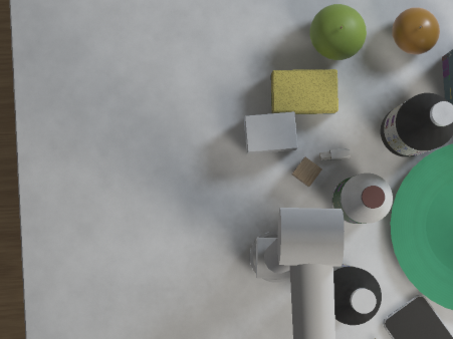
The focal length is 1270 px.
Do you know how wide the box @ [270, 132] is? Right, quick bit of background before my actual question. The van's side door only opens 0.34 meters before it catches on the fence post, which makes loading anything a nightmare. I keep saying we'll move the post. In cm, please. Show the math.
Distance from the camera ≈ 183.2 cm
Edges: (245, 135), (296, 130)
Size in pixels = √((296 - 245)² + (135 - 130)²) = 51 px
Real size = distance from the camera × size in pixels / focal length = 183.2 × 51 / 1270 = 7.4 cm
